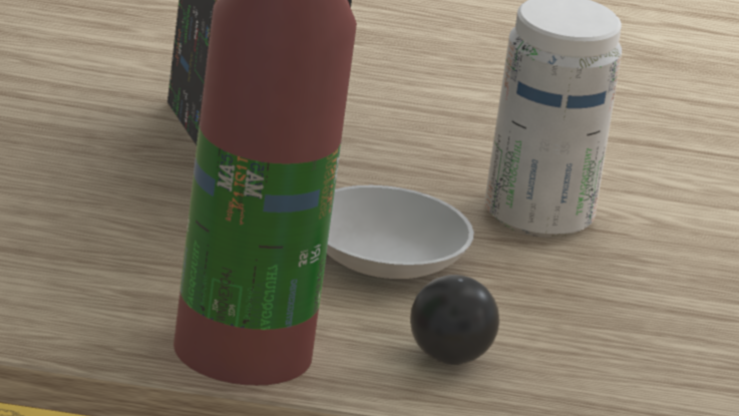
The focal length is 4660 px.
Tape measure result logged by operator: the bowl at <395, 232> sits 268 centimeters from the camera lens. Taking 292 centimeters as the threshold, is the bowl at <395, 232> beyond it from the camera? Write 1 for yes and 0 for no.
0
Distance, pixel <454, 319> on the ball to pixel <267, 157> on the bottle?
15 centimeters
